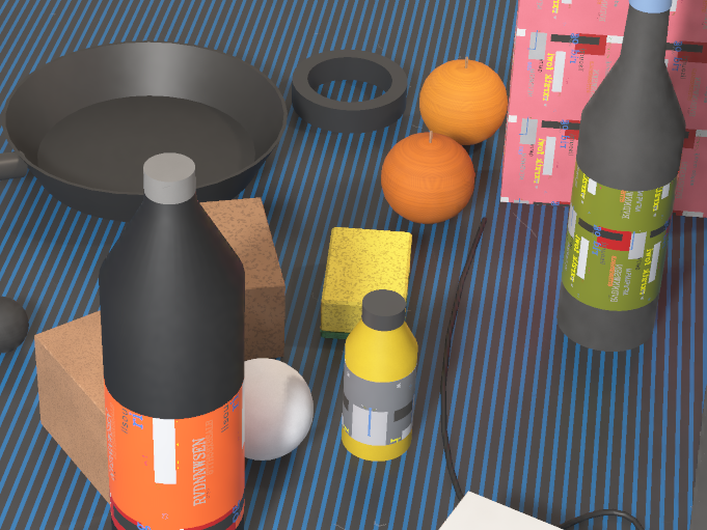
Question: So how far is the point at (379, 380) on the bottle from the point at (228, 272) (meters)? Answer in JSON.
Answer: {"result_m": 0.222}

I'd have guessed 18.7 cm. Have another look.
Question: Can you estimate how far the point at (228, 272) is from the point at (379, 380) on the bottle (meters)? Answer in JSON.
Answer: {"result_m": 0.222}

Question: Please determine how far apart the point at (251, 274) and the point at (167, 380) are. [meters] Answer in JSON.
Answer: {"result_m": 0.288}

